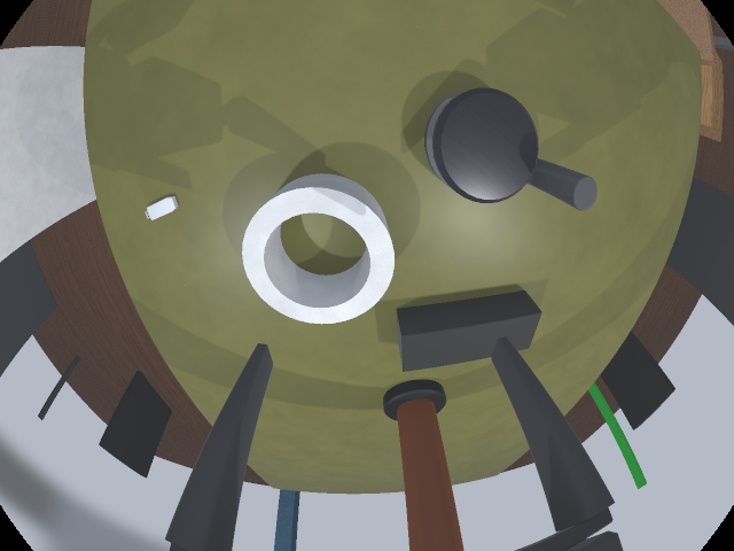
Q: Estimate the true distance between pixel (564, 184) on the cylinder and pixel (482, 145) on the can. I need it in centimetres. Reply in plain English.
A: approx 6.2 cm
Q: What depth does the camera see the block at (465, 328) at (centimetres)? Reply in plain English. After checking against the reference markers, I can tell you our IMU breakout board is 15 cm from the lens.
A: Its depth is about 23.3 cm.
